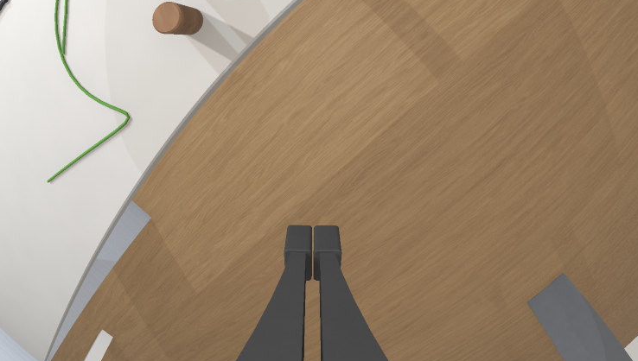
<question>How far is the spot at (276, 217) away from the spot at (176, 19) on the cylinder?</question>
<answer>about 99.4 cm</answer>
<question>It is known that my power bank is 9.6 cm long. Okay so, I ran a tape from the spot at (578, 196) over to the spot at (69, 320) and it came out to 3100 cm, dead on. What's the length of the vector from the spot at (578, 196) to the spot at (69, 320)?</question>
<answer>3100 cm can't be right. It looks like about 199.6 cm.</answer>
